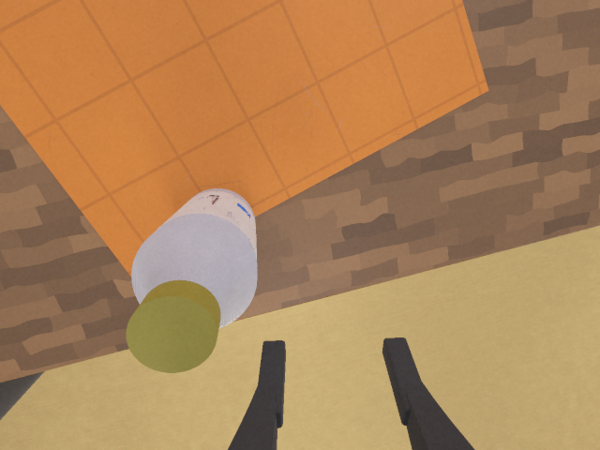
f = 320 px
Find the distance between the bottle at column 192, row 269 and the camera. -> 12.7 centimetres
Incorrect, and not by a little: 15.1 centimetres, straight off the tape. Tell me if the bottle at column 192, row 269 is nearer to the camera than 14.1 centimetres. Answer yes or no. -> no
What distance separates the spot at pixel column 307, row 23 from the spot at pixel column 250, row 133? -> 10.5 centimetres
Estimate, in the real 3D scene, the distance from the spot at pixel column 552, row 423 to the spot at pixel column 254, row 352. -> 157.7 centimetres
